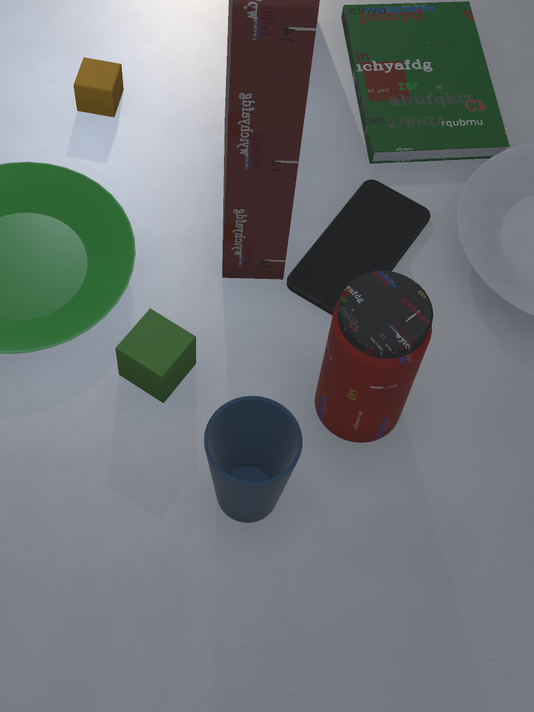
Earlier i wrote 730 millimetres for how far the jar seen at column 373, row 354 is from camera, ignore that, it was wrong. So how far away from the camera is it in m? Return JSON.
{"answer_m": 0.708}
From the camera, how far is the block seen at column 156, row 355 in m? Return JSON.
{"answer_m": 0.807}
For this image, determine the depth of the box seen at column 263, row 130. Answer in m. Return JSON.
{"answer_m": 0.734}
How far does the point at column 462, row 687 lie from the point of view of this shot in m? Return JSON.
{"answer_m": 0.742}
